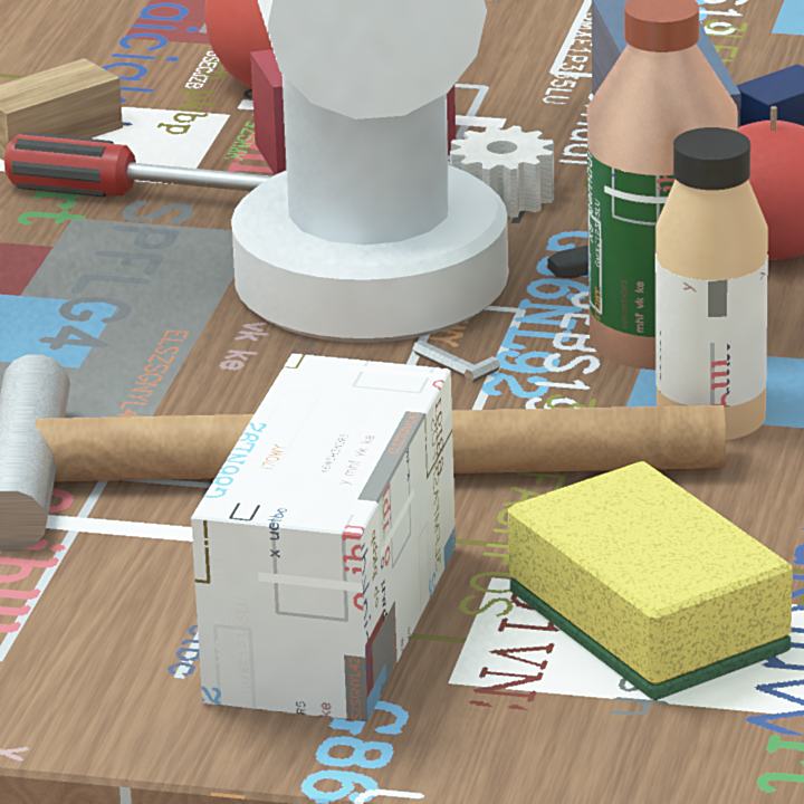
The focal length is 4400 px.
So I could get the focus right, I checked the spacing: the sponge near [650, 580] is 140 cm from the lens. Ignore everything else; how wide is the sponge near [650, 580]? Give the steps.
Depth = 140.0 cm (your figure)
Edges: (595, 655), (702, 504)
Size in pixels = sqrt((702 - 595)^2 + (655 - 504)^2) = 185 px
Actual size = depth * size in pixels / focal length = 140.0 * 185 / 4400 = 5.9 cm
